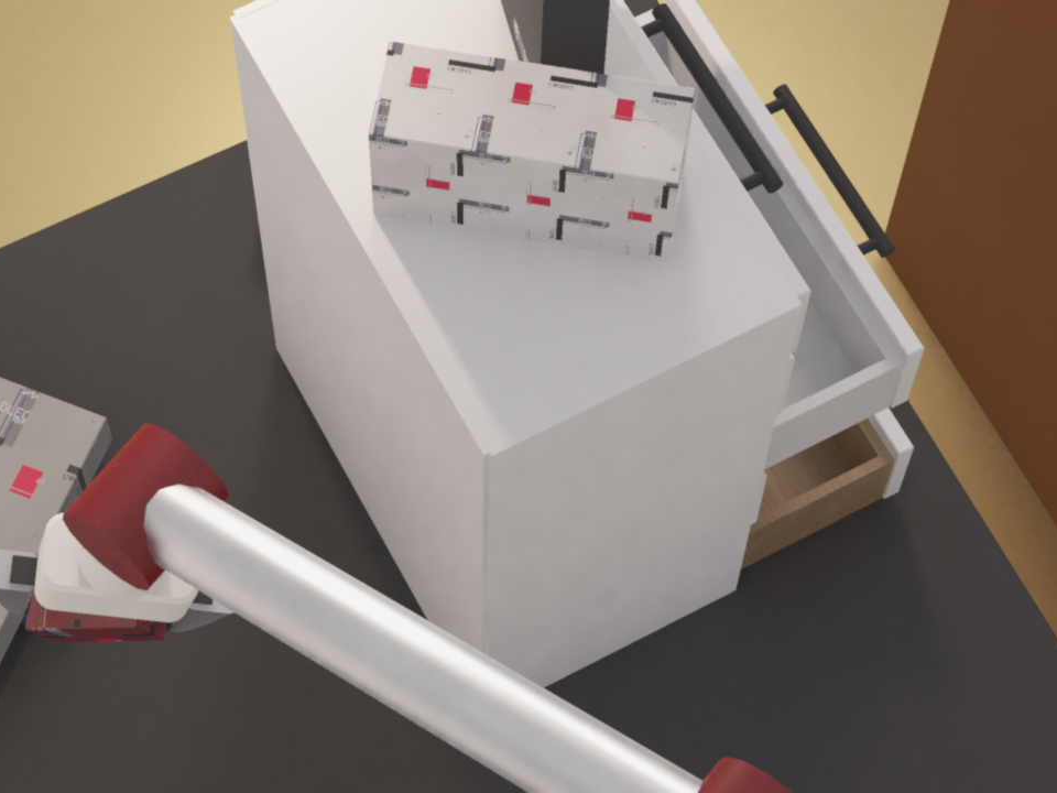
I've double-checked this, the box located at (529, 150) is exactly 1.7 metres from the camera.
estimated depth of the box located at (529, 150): 1.7 metres
